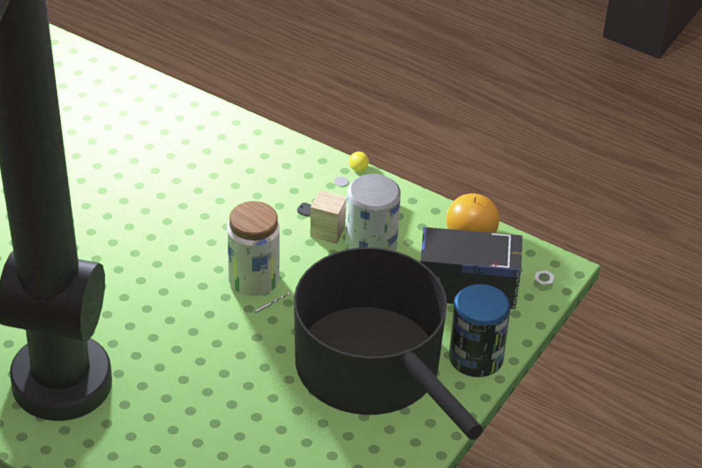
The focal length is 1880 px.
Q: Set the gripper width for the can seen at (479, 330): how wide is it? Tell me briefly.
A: Something like 0.07 metres.
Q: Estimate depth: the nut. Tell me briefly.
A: Estimated at 2.64 metres.
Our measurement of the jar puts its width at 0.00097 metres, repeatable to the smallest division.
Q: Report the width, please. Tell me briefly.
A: Roughly 0.07 metres. The 0.00097 metres figure must have the wrong number or unit.
